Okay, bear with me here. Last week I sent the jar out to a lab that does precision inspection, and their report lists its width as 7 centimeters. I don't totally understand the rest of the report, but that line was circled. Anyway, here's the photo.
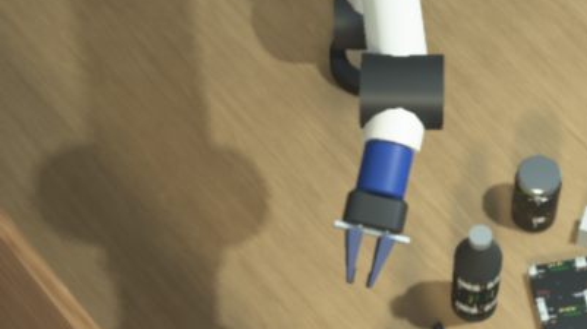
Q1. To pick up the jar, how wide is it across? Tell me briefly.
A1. 7 centimeters wide.

